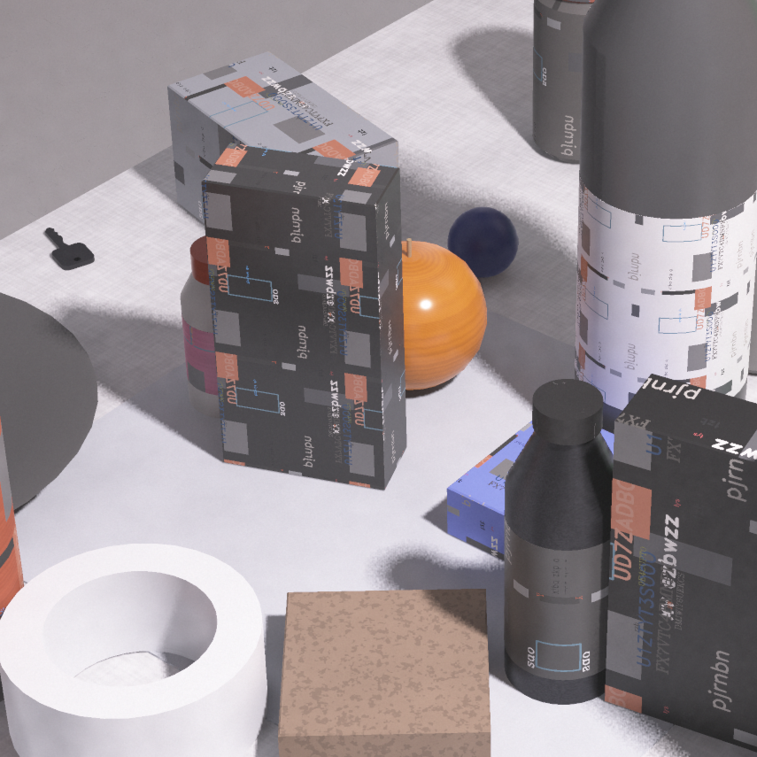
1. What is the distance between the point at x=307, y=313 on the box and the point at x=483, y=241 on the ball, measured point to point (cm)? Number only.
20.7
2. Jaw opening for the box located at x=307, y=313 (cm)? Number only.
9.2
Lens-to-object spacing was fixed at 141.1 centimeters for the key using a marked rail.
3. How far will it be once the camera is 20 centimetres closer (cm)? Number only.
121.1
